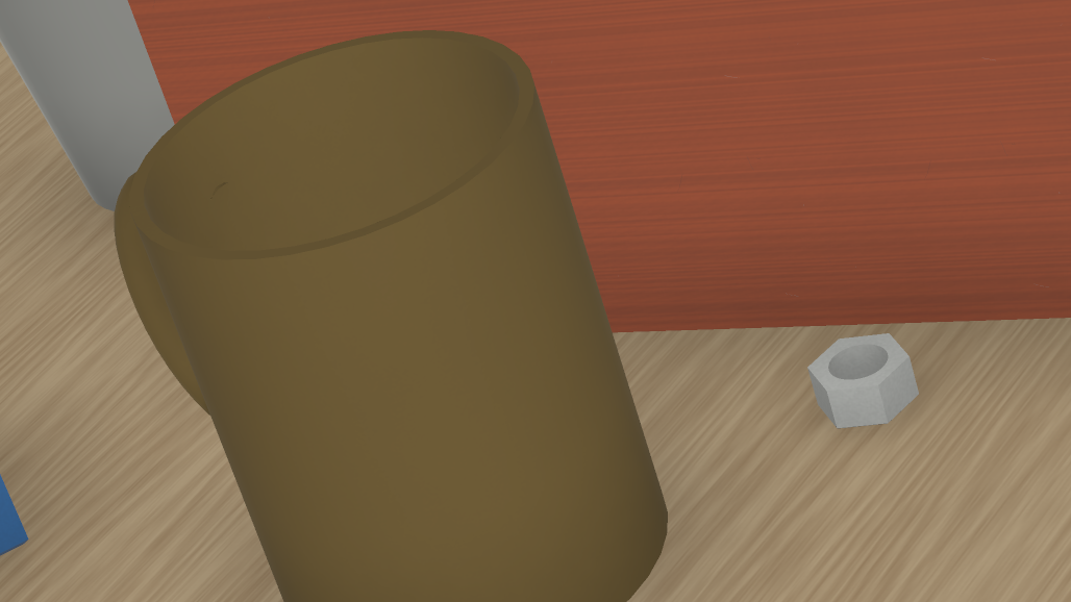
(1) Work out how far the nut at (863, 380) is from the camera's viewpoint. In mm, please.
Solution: ~718 mm
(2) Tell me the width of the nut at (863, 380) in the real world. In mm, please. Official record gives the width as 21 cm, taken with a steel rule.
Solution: 21 cm can't be right. It looks like about 21 mm.
